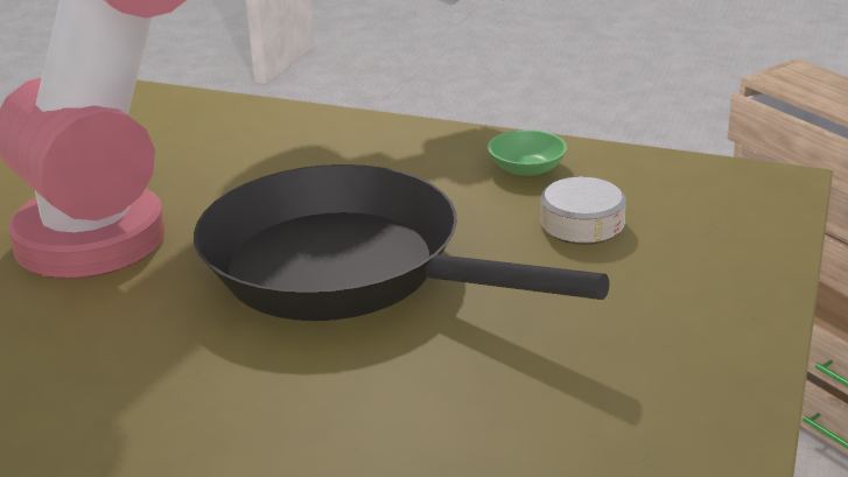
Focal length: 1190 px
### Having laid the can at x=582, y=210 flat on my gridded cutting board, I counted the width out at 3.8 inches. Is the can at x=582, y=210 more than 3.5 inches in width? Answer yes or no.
Yes.

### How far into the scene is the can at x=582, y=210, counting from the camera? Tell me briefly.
53.6 inches from the camera.

